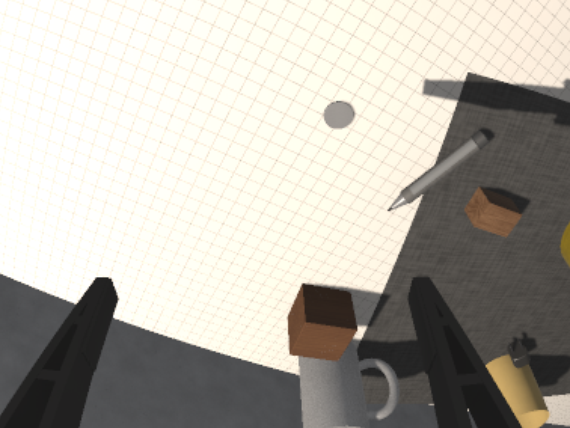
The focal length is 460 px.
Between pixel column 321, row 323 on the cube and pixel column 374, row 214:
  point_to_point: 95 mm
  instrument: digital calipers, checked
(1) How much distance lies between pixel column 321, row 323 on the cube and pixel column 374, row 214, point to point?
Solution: 95 mm
